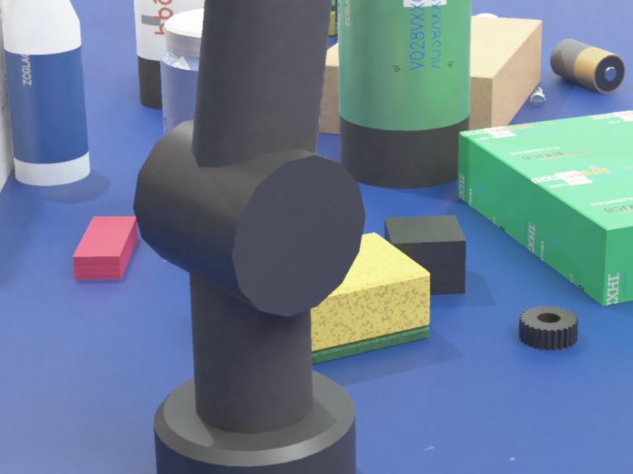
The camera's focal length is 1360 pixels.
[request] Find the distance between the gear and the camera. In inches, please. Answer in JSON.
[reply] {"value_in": 26.1}
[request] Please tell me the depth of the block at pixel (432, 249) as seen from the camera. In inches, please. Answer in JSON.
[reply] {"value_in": 28.3}
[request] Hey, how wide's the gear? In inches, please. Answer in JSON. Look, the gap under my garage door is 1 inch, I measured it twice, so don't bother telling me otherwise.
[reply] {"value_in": 1.1}
